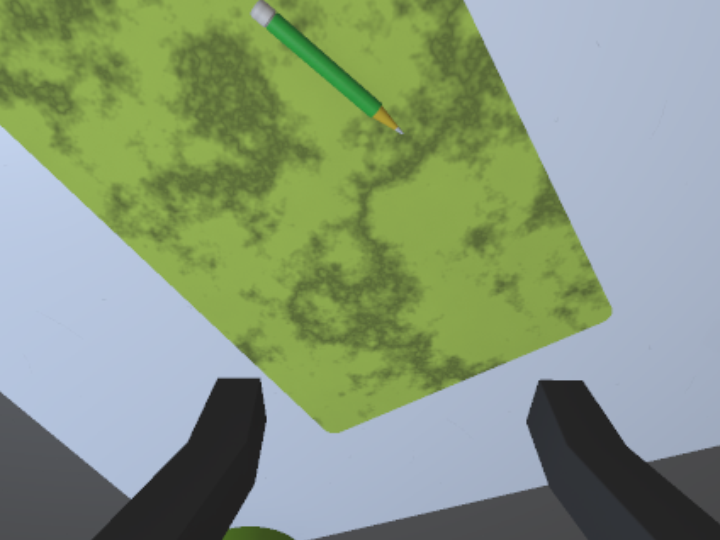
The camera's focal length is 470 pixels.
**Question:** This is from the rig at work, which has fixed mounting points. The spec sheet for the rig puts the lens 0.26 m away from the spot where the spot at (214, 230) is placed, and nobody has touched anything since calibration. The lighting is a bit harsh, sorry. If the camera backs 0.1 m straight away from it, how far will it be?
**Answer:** 0.36 m

